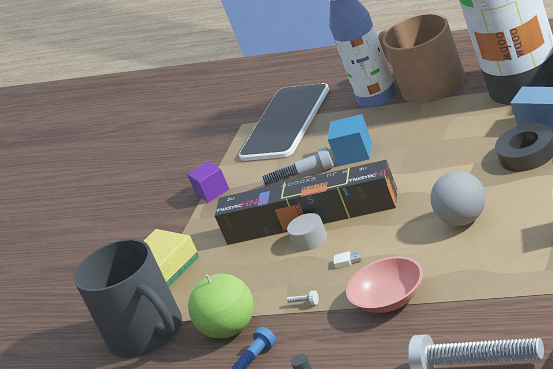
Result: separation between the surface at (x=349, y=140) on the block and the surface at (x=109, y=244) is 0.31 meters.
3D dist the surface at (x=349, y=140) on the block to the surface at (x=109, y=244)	0.31 meters.
